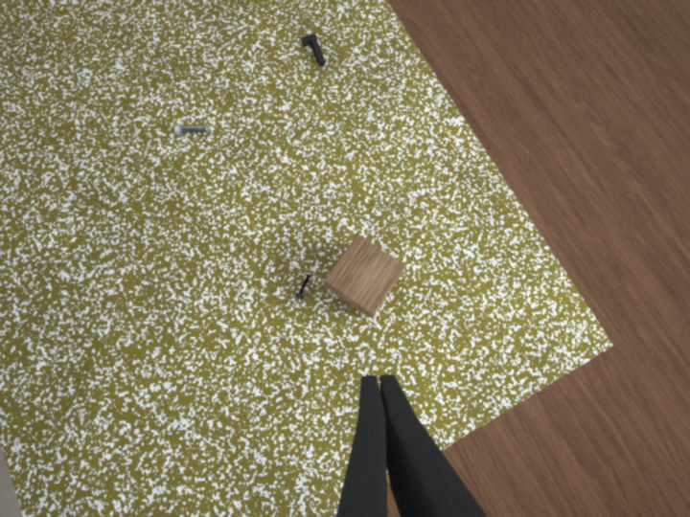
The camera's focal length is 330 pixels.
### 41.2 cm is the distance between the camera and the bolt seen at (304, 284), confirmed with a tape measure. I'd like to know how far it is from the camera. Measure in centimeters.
41.2 cm

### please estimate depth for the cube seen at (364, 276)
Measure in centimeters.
35.8 cm

